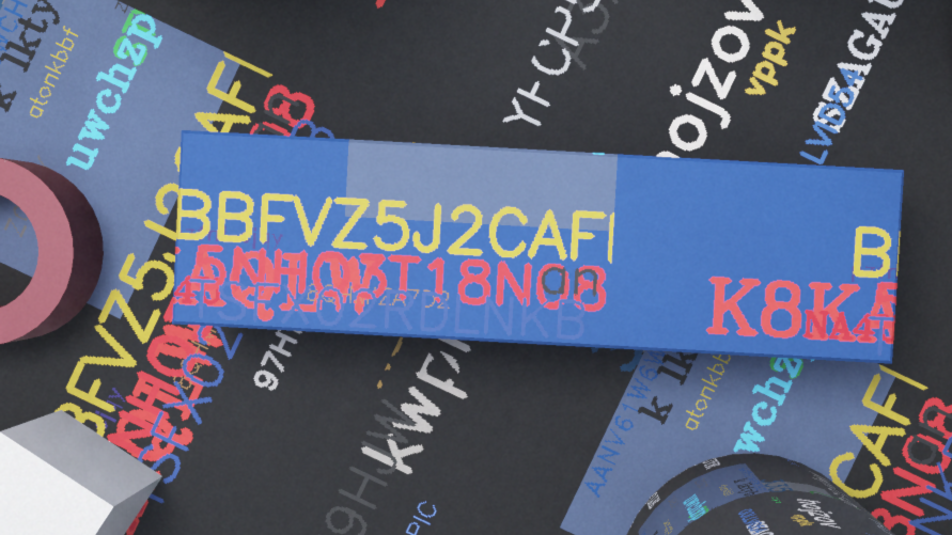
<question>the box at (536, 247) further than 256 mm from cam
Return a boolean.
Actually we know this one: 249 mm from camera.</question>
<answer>False</answer>
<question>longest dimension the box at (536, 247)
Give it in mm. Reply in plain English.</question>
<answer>The true length of the box at (536, 247), not its pixel size, is 168 mm.</answer>
